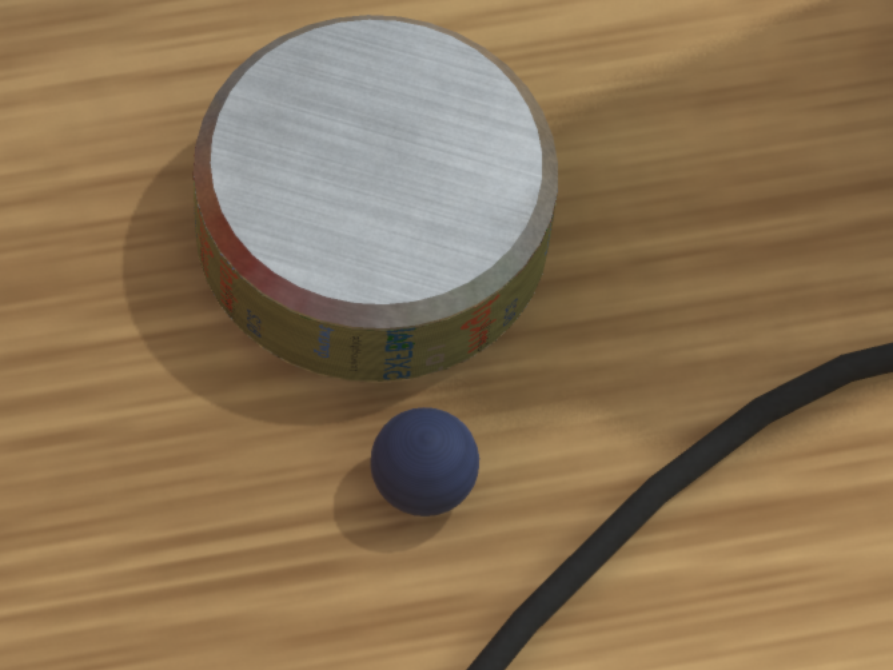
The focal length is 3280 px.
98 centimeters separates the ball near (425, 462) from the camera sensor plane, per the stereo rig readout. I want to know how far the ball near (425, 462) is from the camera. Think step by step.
Distance from the camera ≈ 98.0 cm, as given
Answer: 98.0 cm
